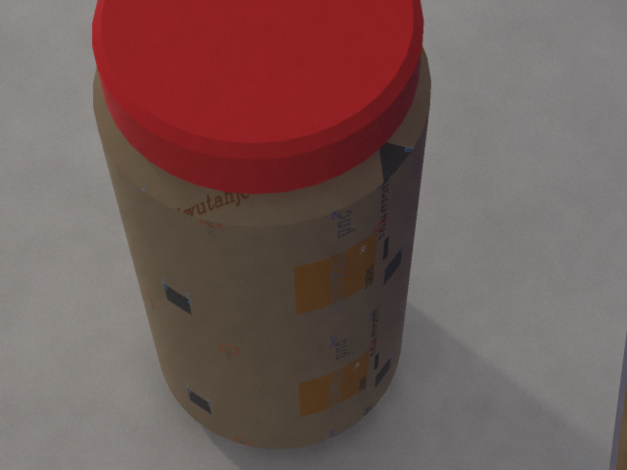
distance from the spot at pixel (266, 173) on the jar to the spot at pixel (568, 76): 19.9 cm
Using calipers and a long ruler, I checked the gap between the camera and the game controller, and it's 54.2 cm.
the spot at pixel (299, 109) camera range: 22 cm
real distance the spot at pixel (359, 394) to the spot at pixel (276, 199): 9.8 cm
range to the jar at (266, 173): 22.2 cm
